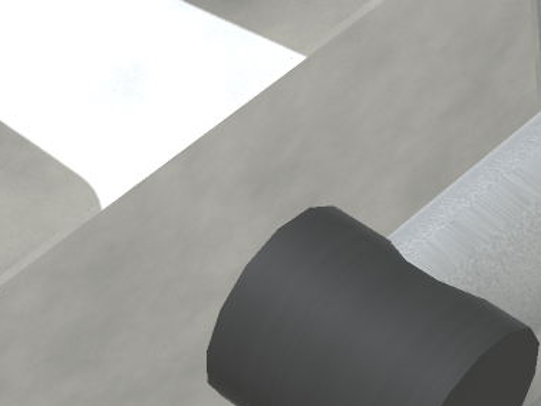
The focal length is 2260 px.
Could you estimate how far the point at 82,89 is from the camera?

942 mm

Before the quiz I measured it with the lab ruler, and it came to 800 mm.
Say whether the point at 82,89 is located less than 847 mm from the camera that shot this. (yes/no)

Yes

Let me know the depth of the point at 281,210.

852 mm

